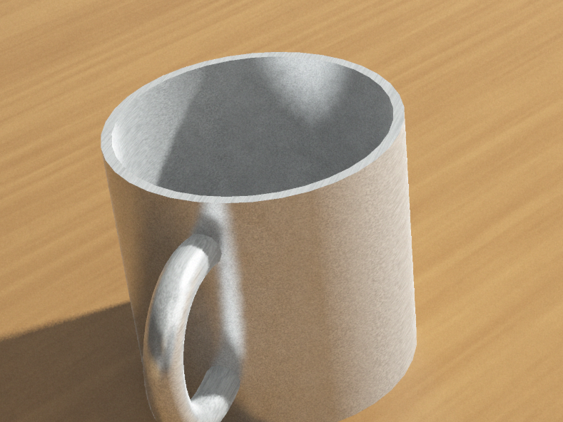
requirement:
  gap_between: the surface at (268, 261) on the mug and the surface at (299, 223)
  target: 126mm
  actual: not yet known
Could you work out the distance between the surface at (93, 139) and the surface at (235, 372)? The Euclidean distance from the surface at (93, 139) to the surface at (235, 372) measures 188mm.
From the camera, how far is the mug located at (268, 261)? Seen from the camera, the mug located at (268, 261) lies at a depth of 358mm.
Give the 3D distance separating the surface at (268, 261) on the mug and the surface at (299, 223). A string stretched from the surface at (268, 261) on the mug to the surface at (299, 223) would measure 13mm.
